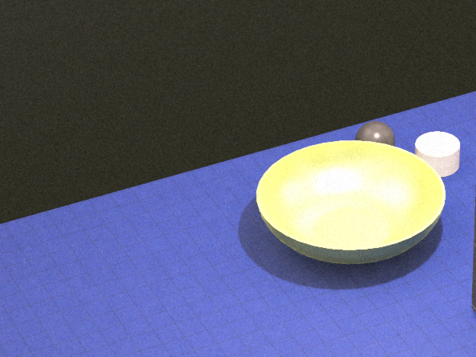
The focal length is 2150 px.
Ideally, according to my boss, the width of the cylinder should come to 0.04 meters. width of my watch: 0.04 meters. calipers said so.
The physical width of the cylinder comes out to 0.05 meters.
